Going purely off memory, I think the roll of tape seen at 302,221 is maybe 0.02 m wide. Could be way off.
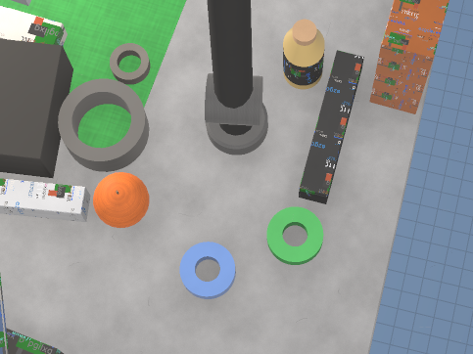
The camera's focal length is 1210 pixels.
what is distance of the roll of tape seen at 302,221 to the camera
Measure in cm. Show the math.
Real size ≈ 7.0 cm
Opposite edges: (266, 235), (322, 235)
Apparent size = 322 - 266 = 56 px
Depth = focal length · real size / apparent size = 1210 · 7.0 / 56 = 151.2 cm
